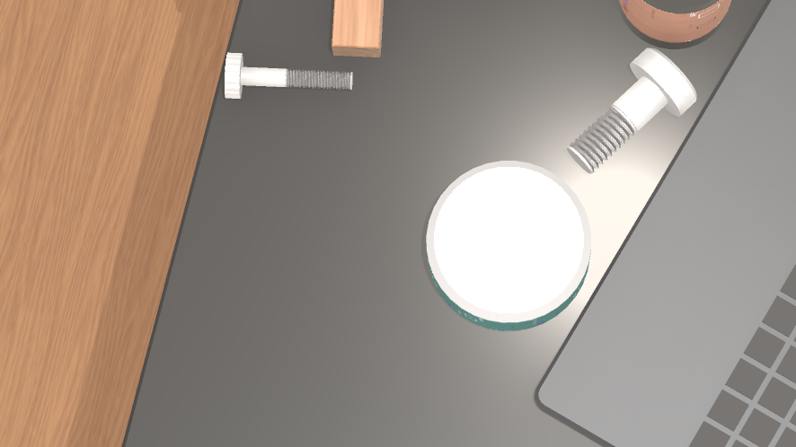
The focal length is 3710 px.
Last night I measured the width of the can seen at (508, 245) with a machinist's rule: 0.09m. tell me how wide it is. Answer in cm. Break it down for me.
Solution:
Physical size ~ 9.0 cm (given)
So the width is 9.0 cm.
